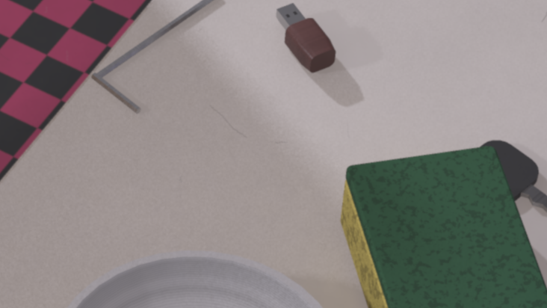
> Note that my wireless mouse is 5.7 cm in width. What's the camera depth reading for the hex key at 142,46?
approx. 128.8 cm
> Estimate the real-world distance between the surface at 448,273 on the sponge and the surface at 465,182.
approx. 4.7 cm
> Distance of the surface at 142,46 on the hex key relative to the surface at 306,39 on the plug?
approx. 6.7 cm
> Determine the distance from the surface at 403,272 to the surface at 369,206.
approx. 3.4 cm
